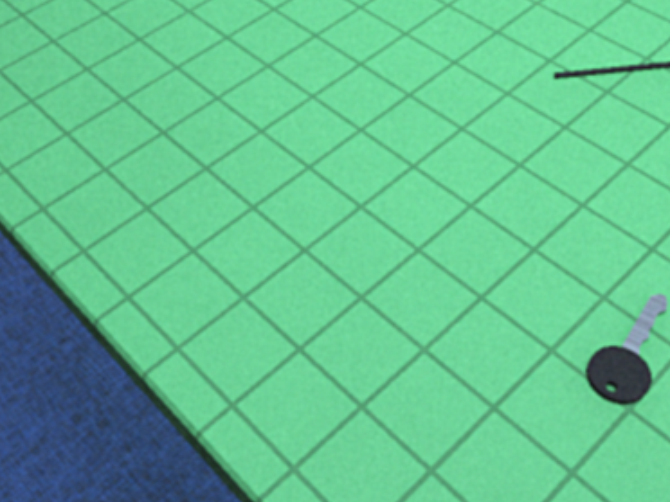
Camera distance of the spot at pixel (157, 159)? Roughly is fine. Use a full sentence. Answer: In camera coordinates, the spot at pixel (157, 159) has a depth of 0.36 m.
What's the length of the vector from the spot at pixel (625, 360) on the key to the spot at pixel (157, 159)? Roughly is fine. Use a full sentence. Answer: The Euclidean distance from the spot at pixel (625, 360) on the key to the spot at pixel (157, 159) measures 0.22 m.
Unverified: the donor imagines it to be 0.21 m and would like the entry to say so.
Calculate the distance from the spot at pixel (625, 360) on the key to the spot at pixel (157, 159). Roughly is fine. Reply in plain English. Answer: Straight-line distance, the spot at pixel (625, 360) on the key to the spot at pixel (157, 159): 0.22 m.
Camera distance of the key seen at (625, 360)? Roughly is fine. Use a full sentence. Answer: Measured from the camera, the key seen at (625, 360) is 0.28 m away.
